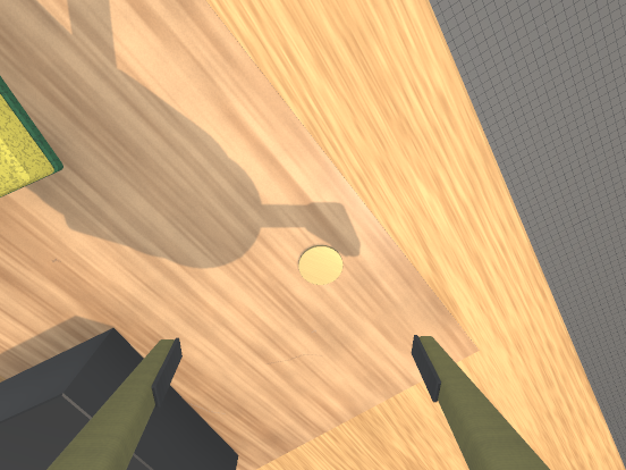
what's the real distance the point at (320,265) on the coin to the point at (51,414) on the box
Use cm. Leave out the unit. 15.9
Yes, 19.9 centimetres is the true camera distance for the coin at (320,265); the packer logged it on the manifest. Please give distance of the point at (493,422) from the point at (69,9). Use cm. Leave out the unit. 23.1
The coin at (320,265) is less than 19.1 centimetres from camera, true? no
